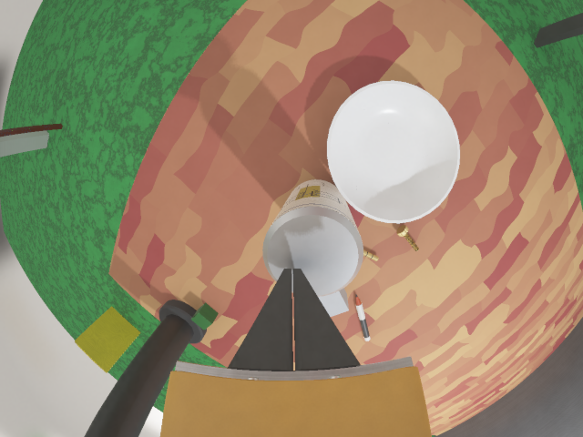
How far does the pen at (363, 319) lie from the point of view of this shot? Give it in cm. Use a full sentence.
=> The distance from the camera to the pen at (363, 319) is 28.7 centimeters.
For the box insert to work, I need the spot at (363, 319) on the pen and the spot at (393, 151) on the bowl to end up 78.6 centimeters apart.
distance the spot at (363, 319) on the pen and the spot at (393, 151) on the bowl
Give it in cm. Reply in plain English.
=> Straight-line distance, the spot at (363, 319) on the pen to the spot at (393, 151) on the bowl: 22.2 centimeters.
